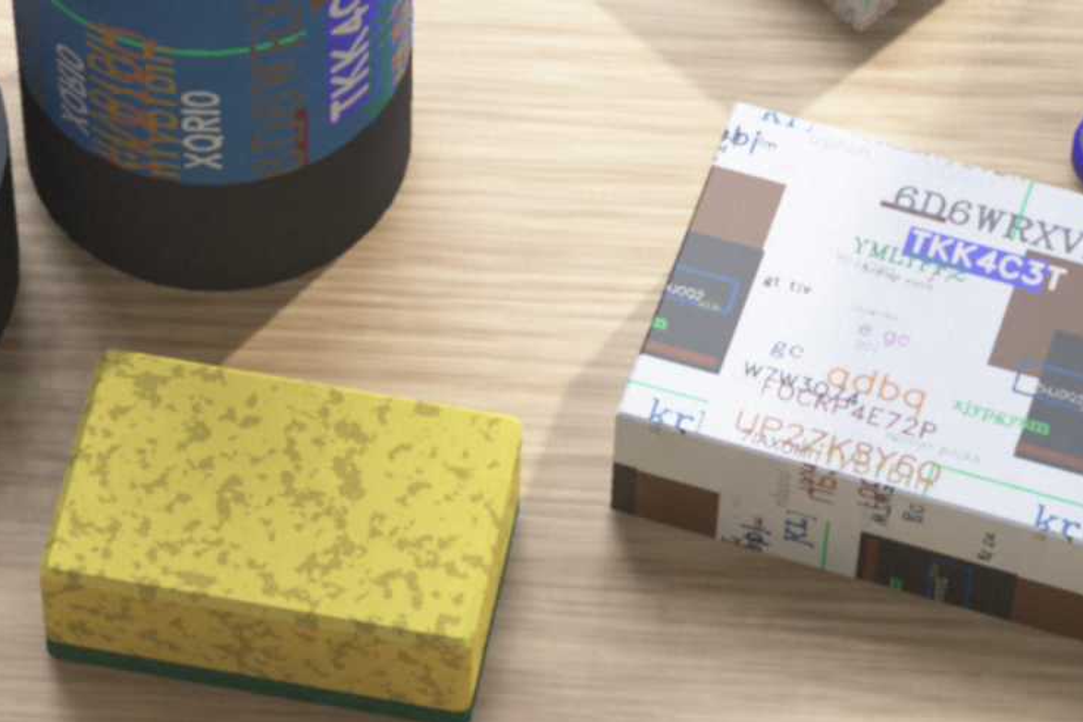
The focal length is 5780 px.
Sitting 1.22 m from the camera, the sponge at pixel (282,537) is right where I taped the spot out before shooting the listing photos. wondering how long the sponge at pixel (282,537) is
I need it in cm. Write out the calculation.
Distance from the camera ≈ 122.0 cm, as given
Edges: (59, 498), (503, 575)
Size in the image = √((503 − 59)² + (575 − 498)²) = 451 px
Real size = distance from the camera × size in the image / focal length = 122.0 × 451 / 5780 = 9.5 cm
